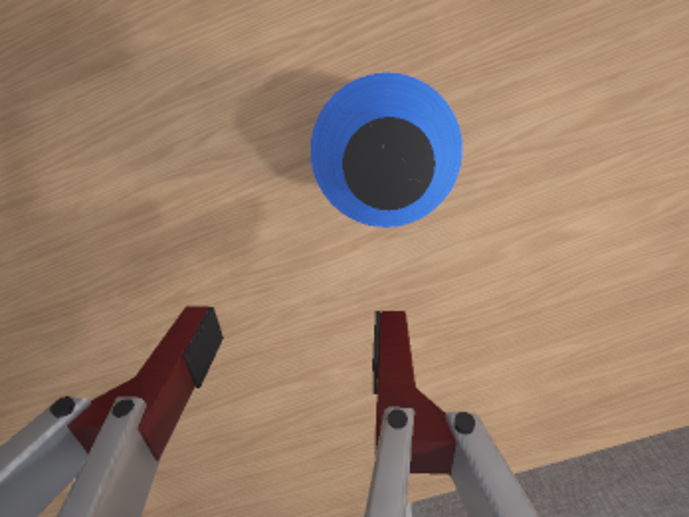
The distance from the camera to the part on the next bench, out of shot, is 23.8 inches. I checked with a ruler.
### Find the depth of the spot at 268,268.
11.7 inches

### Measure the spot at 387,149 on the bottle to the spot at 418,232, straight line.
6.2 inches

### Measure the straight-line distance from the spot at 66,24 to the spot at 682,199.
16.3 inches

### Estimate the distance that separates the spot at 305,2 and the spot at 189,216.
6.3 inches

